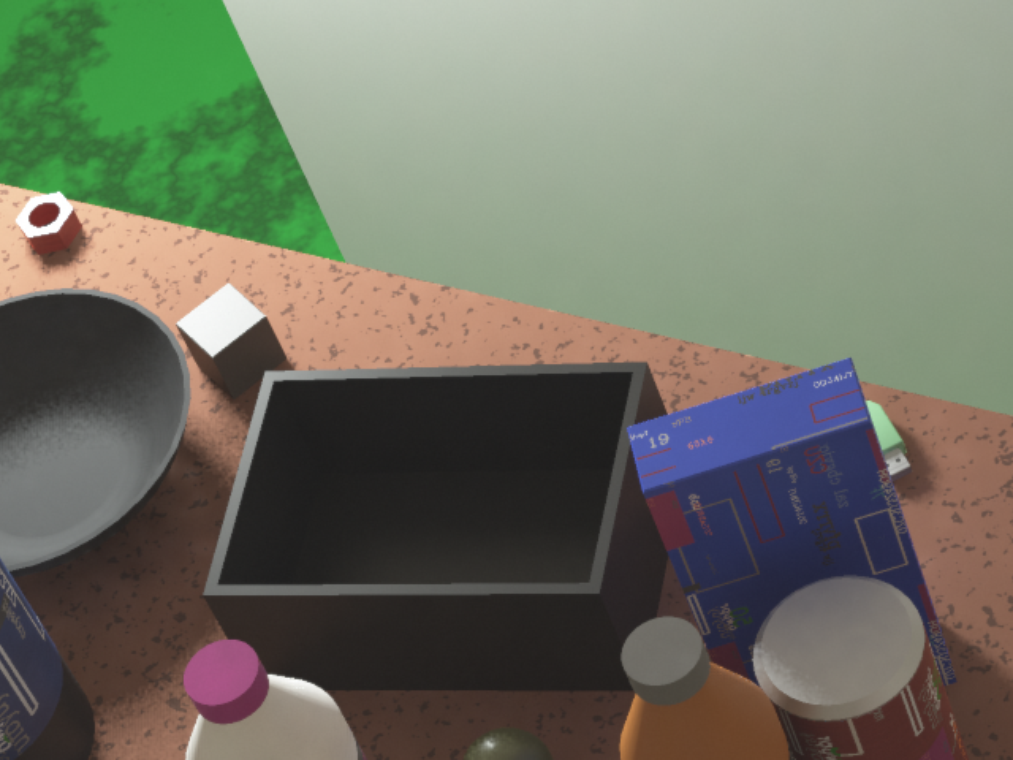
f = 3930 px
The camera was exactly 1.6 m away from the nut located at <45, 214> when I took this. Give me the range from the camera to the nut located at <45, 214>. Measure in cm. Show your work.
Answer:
Depth = 160.0 cm (given)
There's nothing to calculate: the depth is 160.0 cm.
